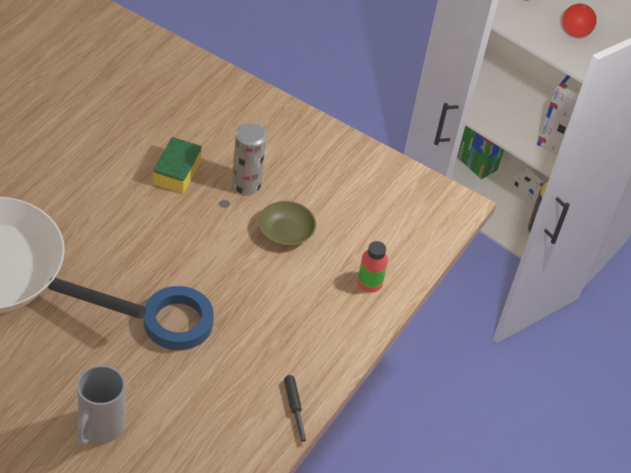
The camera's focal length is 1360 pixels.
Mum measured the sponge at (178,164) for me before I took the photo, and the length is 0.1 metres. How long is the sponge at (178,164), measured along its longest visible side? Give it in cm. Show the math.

Real span: about 10.0 cm (from the question)
No estimate is needed, so the answer is 10.0 cm.
